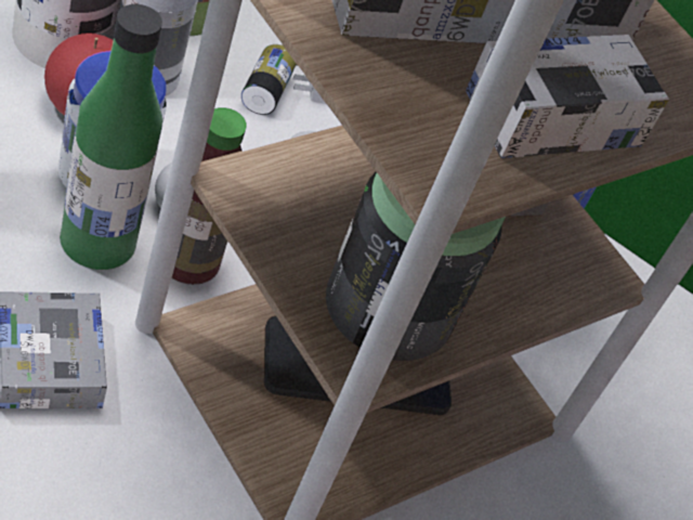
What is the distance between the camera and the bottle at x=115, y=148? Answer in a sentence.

Measured from the camera, the bottle at x=115, y=148 is 981 millimetres away.

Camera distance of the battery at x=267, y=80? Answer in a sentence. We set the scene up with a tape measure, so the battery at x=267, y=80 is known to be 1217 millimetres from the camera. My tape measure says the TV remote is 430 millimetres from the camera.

Relative to the camera, the battery at x=267, y=80 sits at a depth of 1217 millimetres.

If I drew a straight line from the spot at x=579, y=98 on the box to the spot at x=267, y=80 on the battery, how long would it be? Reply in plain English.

Straight-line distance, the spot at x=579, y=98 on the box to the spot at x=267, y=80 on the battery: 514 millimetres.

